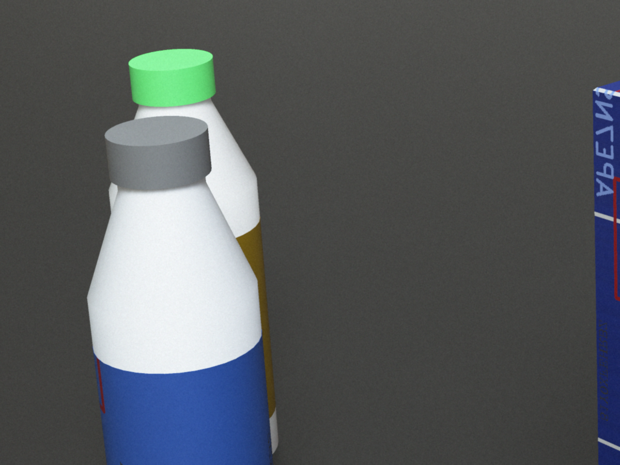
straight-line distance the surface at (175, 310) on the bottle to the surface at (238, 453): 2 in
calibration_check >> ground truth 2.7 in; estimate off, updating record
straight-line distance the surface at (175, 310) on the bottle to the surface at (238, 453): 2.7 in
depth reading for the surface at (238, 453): 28 in
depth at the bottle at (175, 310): 26.9 in
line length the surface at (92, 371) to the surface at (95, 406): 1.8 in
